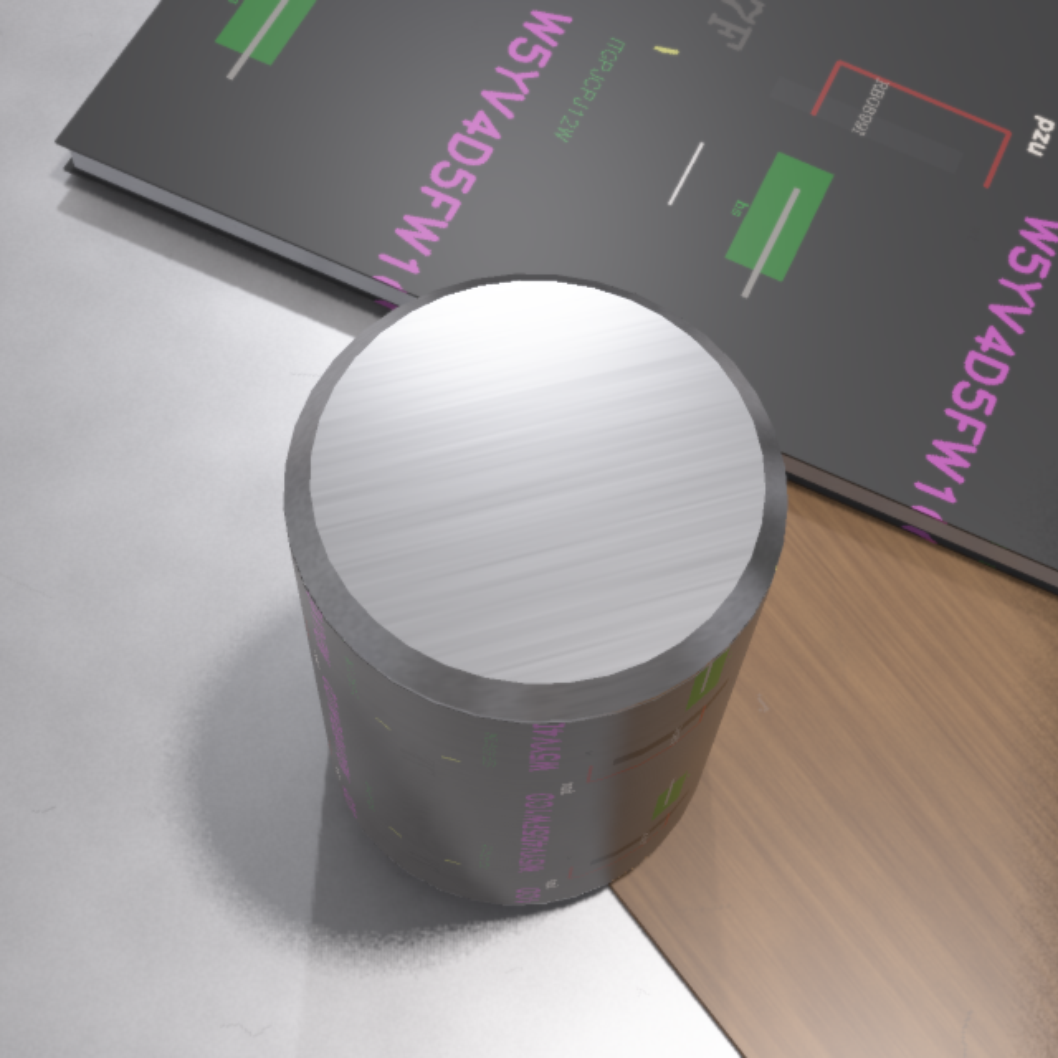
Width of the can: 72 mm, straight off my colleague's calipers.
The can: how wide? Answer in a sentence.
The width across the can works out to 72 mm.

